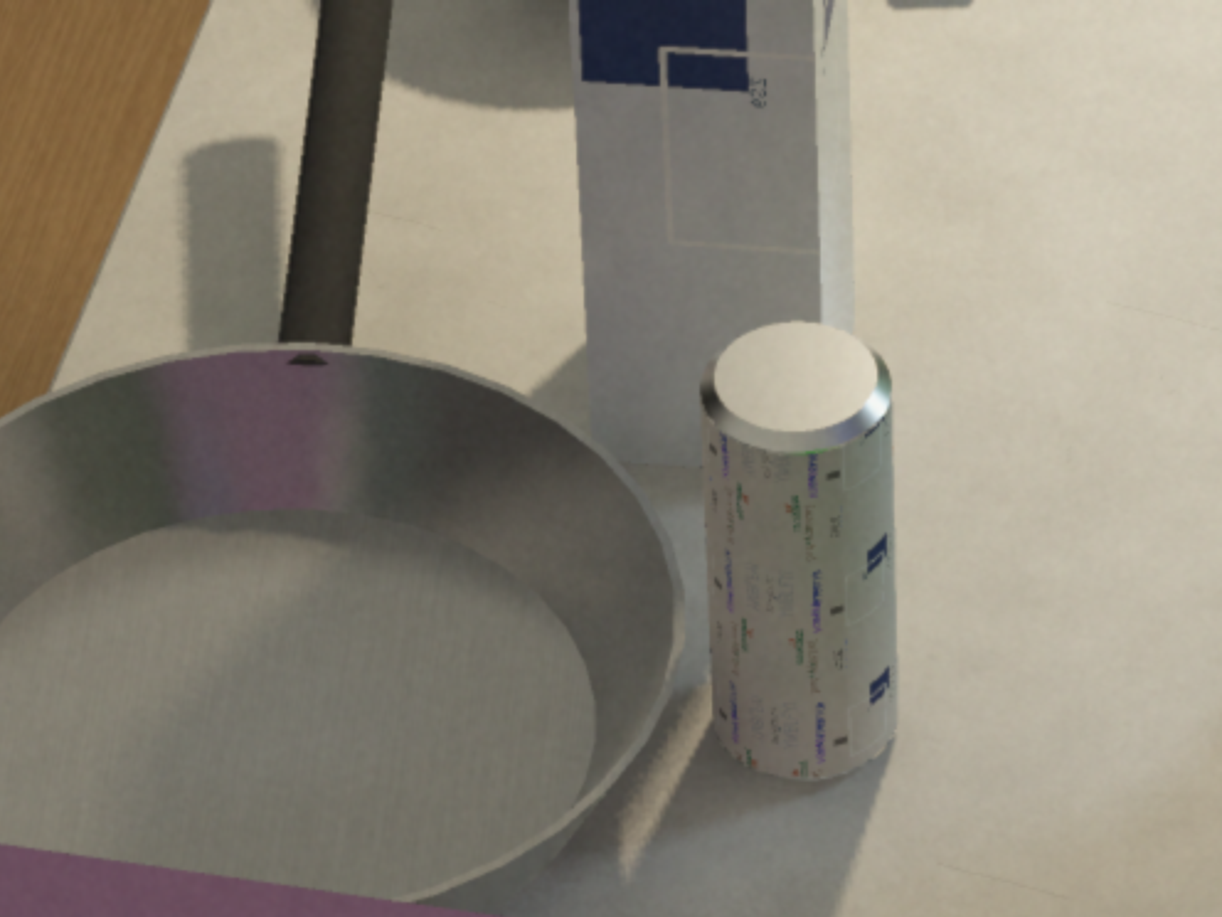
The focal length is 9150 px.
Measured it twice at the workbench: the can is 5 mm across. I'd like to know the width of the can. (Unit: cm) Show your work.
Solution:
5 mm can't be right, so I'll go by the picture.
Distance from the camera ≈ 254.6 cm
Edge pixels: (708, 555), (893, 548)
Span in pixels = √((893 - 708)² + (555 - 548)²) = 185 px
Physical span = distance from the camera × span in pixels / focal length = 254.6 × 185 / 9150 = 5.1 cm
